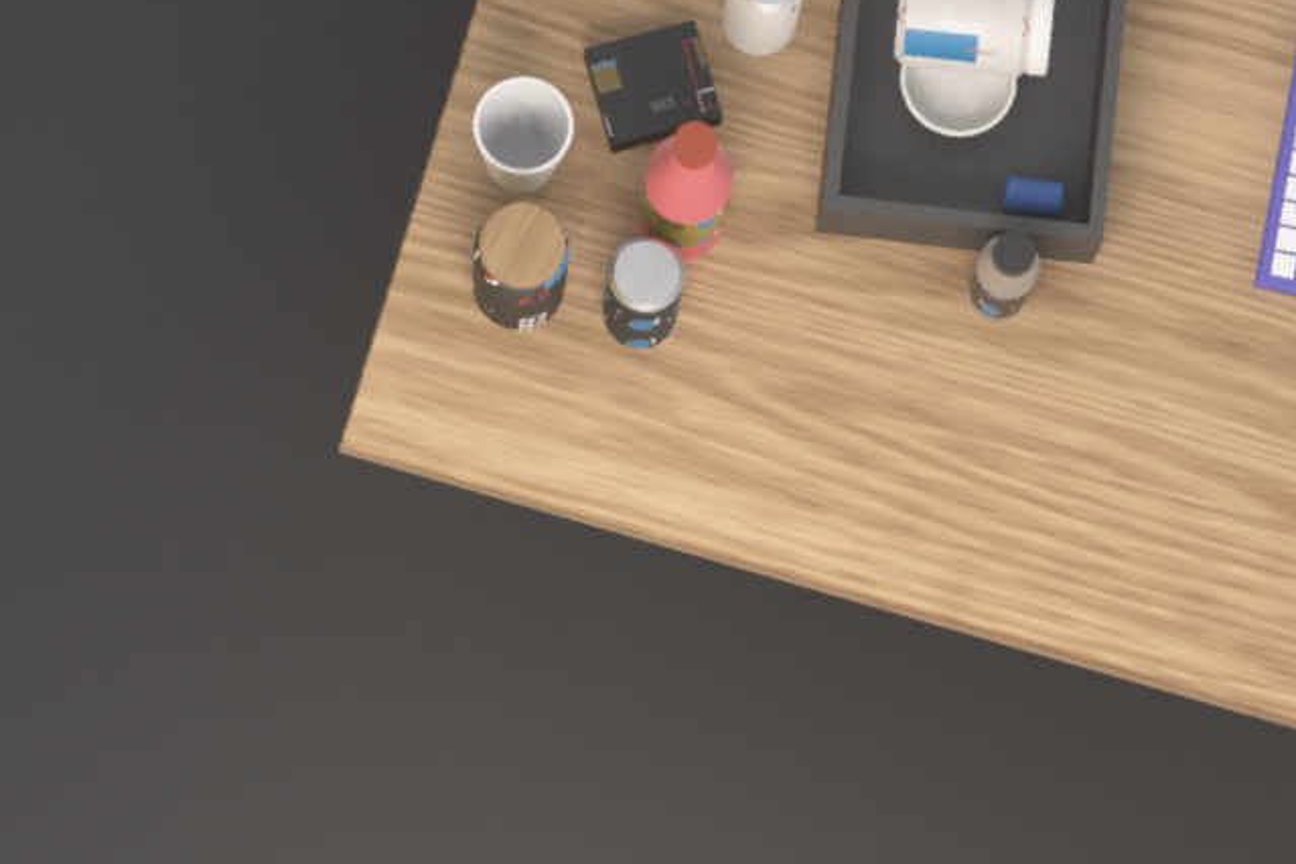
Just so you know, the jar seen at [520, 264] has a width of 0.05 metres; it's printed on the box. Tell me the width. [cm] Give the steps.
Actual size = 5.0 cm, as given
So the width is 5.0 cm.
